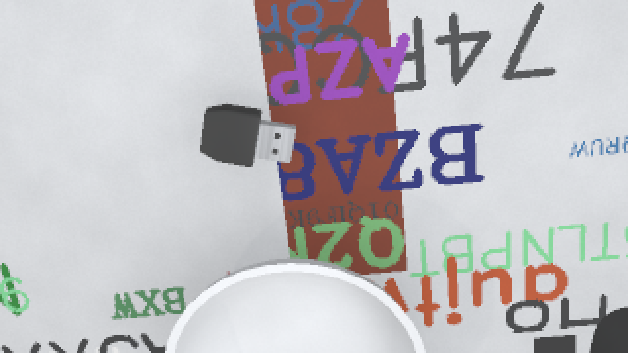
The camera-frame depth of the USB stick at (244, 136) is 8.2 inches.
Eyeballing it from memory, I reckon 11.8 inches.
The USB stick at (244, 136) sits 8.2 inches from the camera.
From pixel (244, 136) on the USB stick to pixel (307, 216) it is 1.5 inches.
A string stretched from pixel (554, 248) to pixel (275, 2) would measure 5.1 inches.
